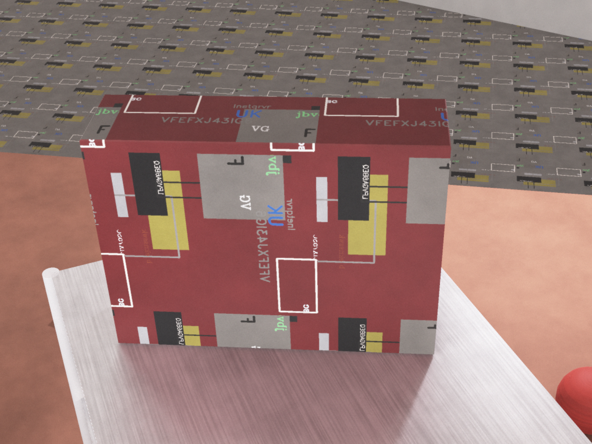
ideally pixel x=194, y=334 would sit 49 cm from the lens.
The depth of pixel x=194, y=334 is 65.7 cm.
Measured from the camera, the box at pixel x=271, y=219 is 59.2 cm away.
